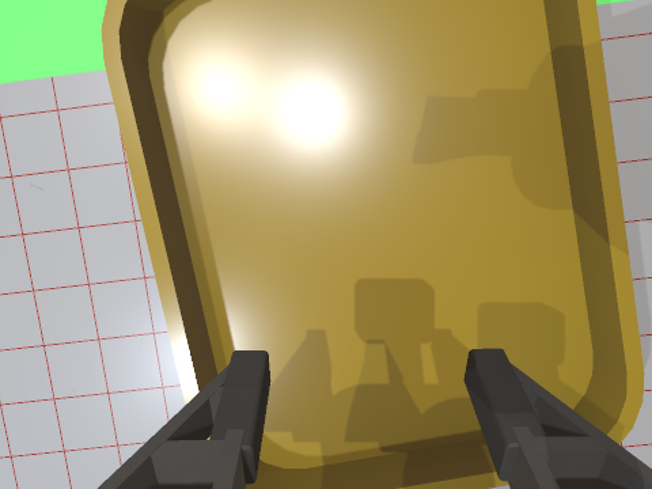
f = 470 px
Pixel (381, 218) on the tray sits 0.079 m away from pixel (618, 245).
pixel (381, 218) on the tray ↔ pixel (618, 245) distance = 0.079 m
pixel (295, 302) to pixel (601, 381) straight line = 0.117 m
